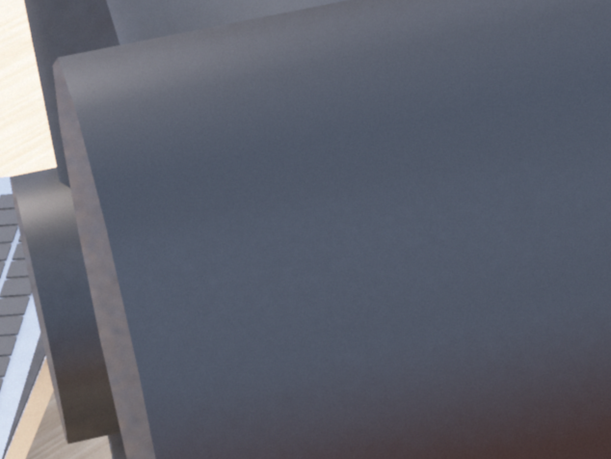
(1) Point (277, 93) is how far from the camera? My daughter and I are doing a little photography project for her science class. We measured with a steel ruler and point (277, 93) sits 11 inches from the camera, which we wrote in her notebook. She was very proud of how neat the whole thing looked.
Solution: 11 inches
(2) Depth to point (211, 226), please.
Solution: about 10.6 inches
